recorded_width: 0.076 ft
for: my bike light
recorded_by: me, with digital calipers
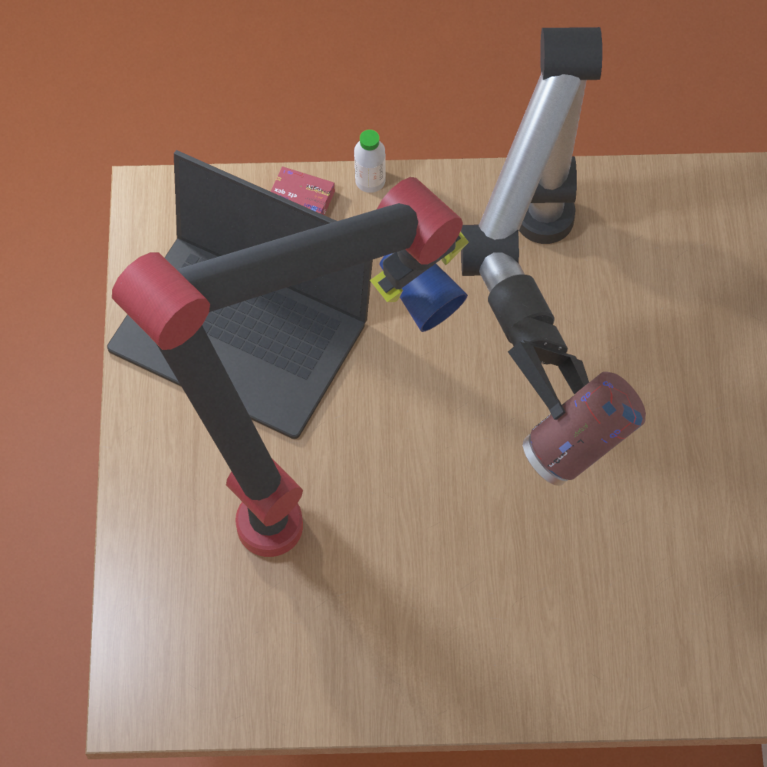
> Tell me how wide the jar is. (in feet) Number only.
0.3
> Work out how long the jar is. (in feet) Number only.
0.5
